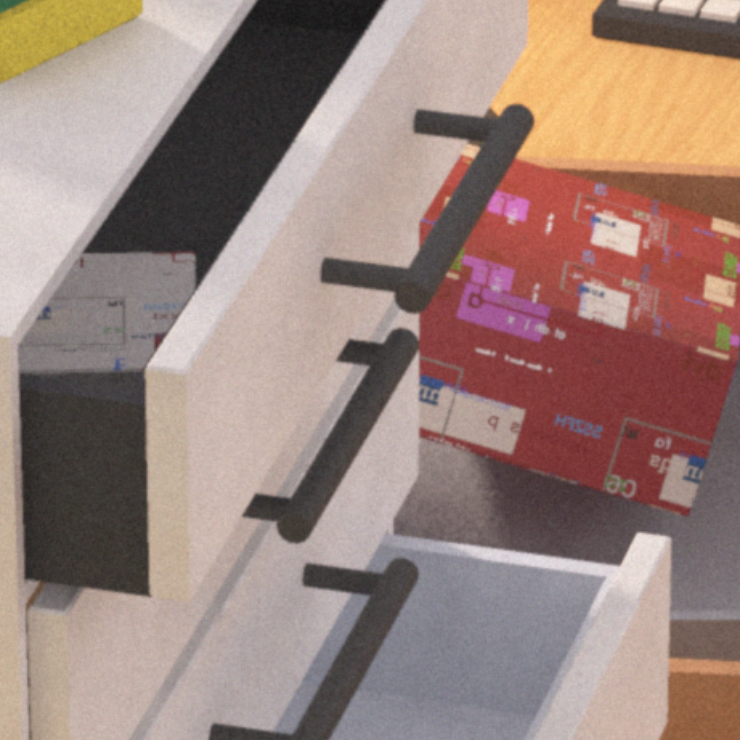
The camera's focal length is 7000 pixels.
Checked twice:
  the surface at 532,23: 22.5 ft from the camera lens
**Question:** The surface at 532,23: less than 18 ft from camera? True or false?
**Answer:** False.

